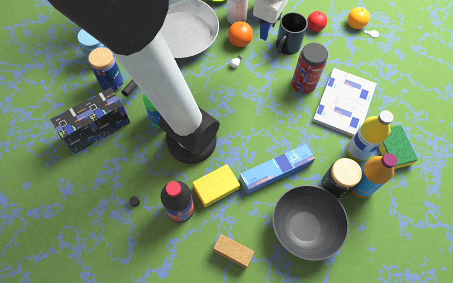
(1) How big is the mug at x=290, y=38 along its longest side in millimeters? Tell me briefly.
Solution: About 120 millimetres.
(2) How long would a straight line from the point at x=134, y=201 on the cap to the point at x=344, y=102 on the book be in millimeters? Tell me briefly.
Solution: Approximately 627 millimetres.
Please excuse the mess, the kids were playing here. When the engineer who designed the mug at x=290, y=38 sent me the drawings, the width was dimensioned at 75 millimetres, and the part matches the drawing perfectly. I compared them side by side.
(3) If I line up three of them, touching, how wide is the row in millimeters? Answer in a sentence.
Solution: It works out to 225 millimetres.
